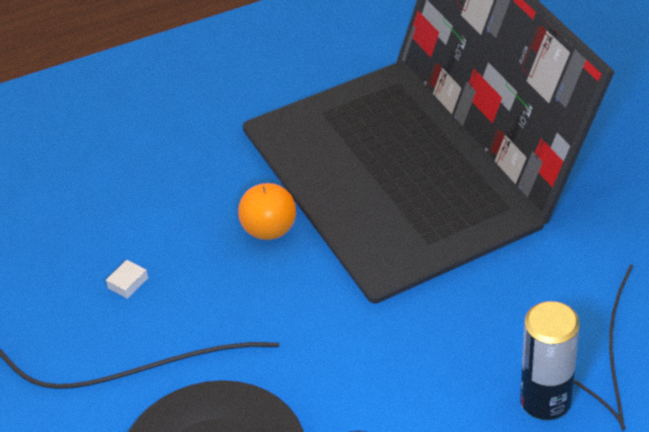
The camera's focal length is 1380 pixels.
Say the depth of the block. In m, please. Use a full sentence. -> Relative to the camera, the block sits at a depth of 1.56 meters.
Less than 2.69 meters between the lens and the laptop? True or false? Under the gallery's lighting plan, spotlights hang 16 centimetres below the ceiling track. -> true
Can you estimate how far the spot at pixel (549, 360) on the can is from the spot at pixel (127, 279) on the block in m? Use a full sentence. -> The 3D distance between the spot at pixel (127, 279) on the block and the spot at pixel (549, 360) on the can comes to 0.5 meters.
